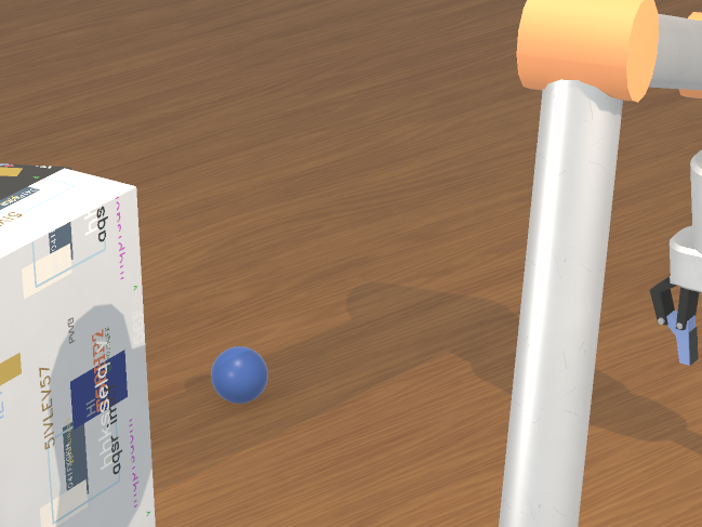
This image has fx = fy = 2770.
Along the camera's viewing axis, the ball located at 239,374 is 205 centimeters out.
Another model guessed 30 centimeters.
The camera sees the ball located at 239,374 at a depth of 205 centimeters.
